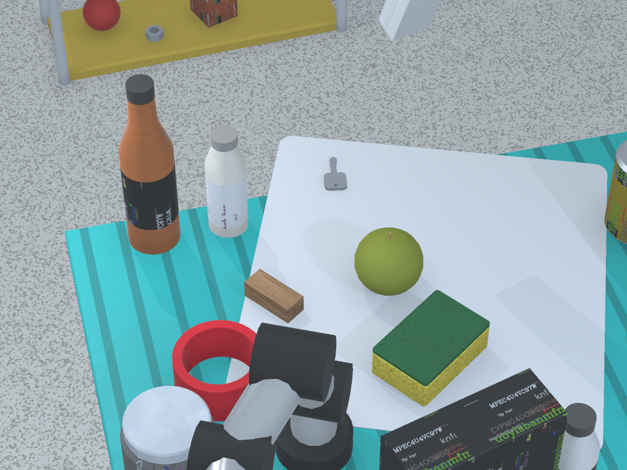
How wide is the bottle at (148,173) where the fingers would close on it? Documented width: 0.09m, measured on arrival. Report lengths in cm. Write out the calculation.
Actual span ≈ 9.0 cm (as stated)
There's nothing to calculate: the width is 9.0 cm.
